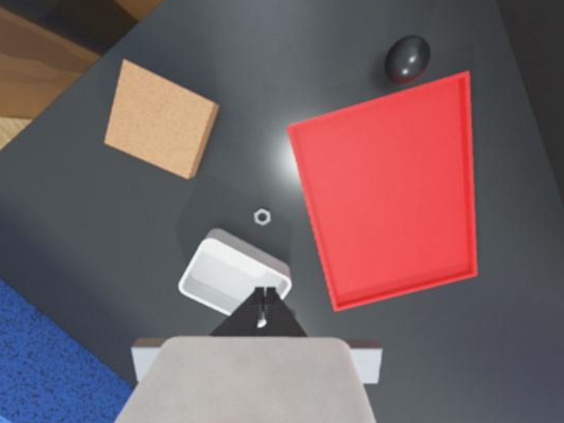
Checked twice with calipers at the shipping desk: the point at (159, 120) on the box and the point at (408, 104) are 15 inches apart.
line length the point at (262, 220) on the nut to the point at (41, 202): 15 inches
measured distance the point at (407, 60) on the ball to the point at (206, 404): 16 inches
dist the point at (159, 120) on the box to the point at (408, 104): 15 inches
